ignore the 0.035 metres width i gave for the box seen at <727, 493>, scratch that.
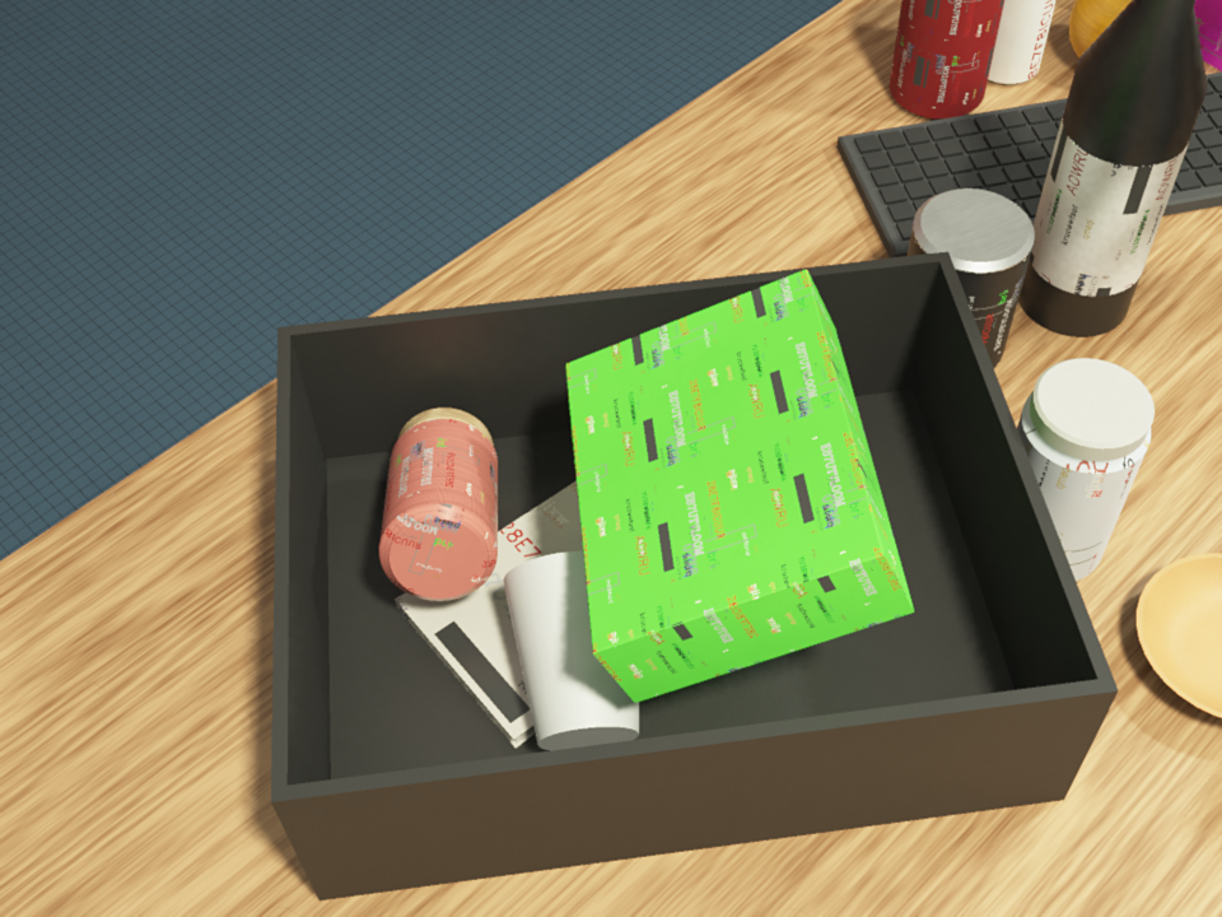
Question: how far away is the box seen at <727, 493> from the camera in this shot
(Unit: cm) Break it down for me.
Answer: Actual size ≈ 15.0 cm
Edge pixels: (582, 530), (865, 439)
Size in pixels = √((865 − 582)² + (530 − 439)²) = 297 px
Focal length ≈ 1470 px
Depth = focal length × actual size / size in pixels = 1470 × 15.0 / 297 = 74.2 cm
